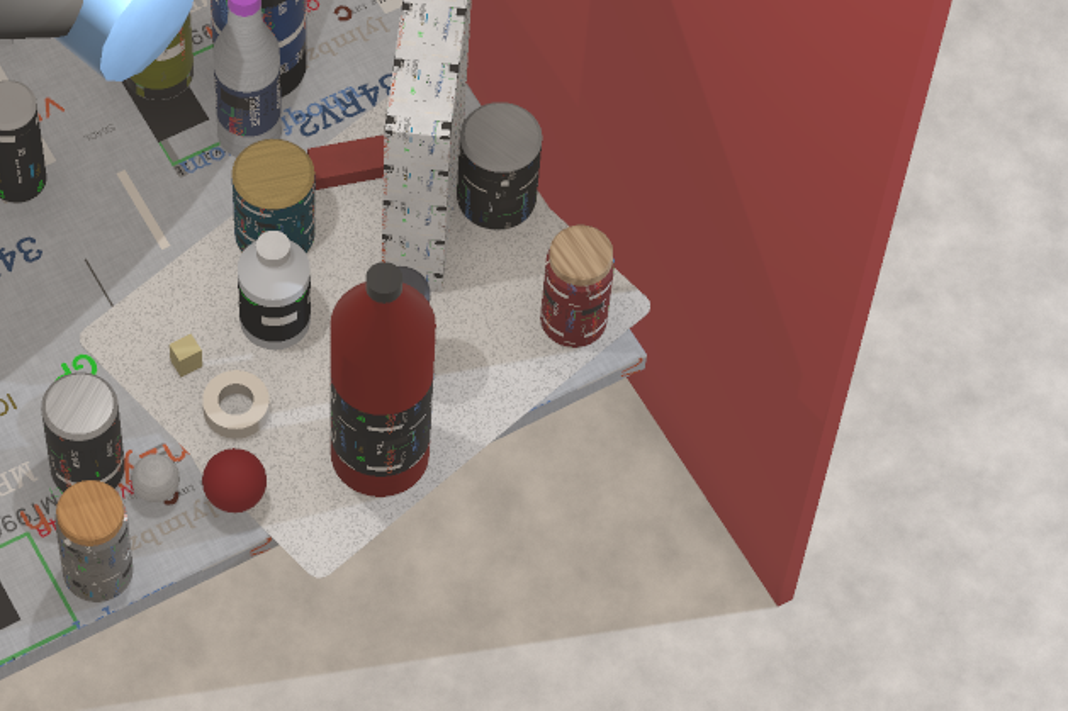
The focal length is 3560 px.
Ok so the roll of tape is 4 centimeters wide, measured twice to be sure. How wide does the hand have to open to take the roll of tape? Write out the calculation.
Real size ≈ 4.0 cm (as stated)
No estimate is needed, so the answer is 4.0 cm.
